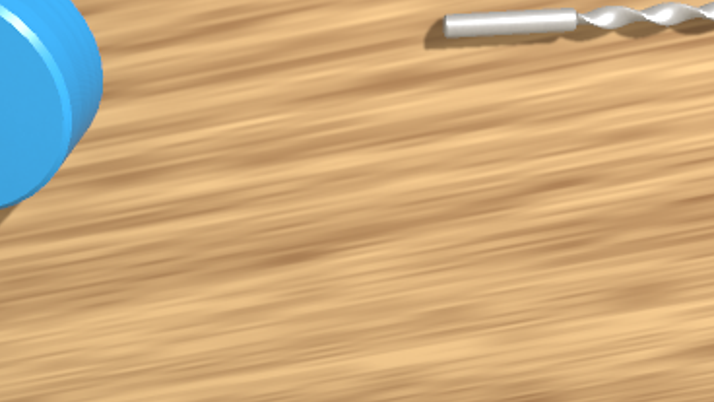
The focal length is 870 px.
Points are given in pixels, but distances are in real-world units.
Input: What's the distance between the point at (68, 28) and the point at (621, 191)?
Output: Roughly 11.7 cm
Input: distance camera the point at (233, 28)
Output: Roughly 17.1 cm
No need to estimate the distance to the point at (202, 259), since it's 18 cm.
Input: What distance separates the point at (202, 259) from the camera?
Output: 18 cm
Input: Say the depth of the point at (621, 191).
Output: Roughly 17 cm
